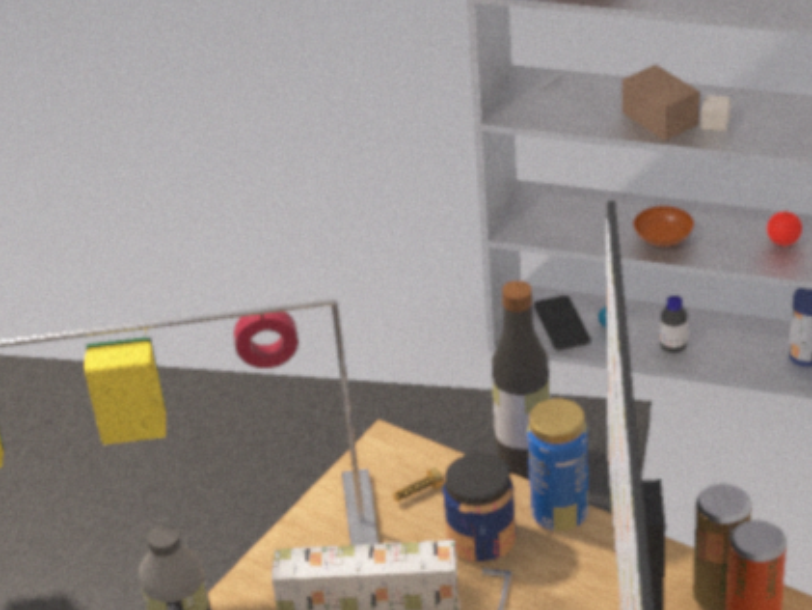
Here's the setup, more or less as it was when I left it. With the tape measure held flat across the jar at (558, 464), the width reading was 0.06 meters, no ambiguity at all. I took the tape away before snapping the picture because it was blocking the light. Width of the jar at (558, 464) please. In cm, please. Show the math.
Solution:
True span = 6.0 cm (from the question)
So the width is 6.0 cm.
